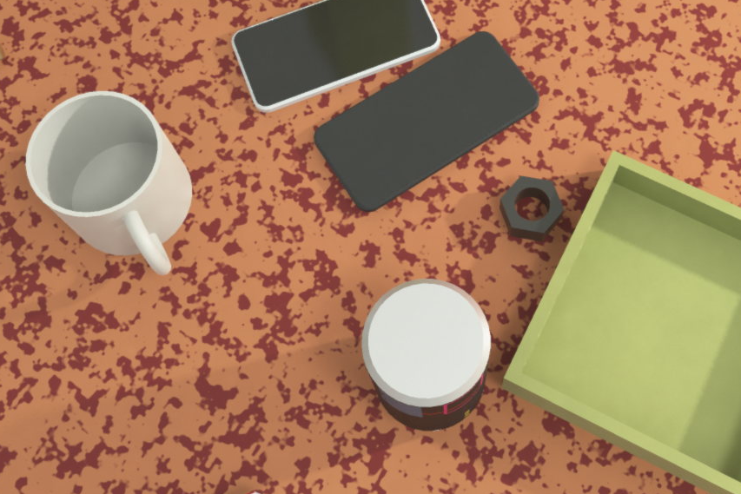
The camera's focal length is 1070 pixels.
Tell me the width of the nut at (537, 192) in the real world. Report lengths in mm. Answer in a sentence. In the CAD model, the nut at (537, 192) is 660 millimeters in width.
I think there's been a mix-up: it looks like 43 millimeters, not 660 millimeters.
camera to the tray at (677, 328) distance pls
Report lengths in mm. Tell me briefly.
Around 720 millimeters.
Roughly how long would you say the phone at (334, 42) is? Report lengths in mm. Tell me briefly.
About 145 millimeters, I think.
